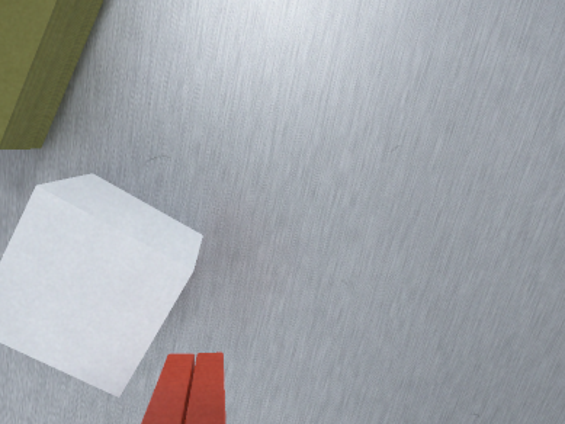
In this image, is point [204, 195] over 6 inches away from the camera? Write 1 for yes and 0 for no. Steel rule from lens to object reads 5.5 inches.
0
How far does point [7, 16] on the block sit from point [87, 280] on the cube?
2.7 inches
